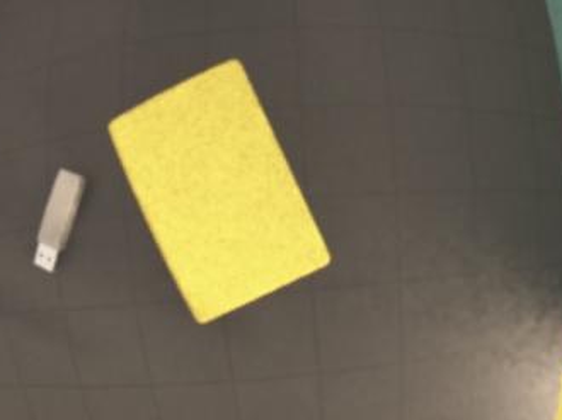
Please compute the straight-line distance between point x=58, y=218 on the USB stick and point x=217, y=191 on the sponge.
93 millimetres.
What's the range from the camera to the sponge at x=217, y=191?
142 millimetres.
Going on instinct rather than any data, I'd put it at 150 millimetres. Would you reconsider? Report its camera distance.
142 millimetres.
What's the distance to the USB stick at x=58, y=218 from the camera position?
172 millimetres.
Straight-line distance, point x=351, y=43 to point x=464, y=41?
64 millimetres.
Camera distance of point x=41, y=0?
180 millimetres.
